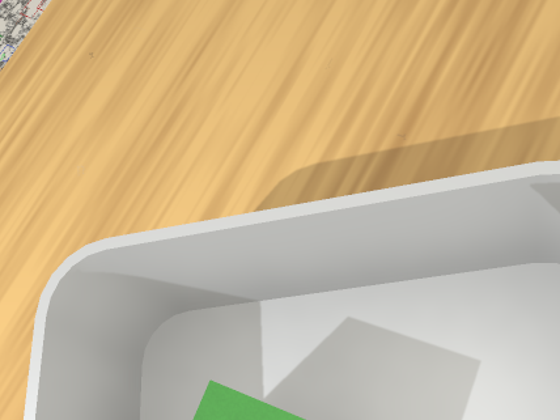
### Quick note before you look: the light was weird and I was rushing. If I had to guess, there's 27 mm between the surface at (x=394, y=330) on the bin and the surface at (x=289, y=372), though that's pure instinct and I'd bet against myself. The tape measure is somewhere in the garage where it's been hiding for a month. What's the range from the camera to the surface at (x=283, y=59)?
283 mm

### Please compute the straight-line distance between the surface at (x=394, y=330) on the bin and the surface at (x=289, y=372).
36 mm

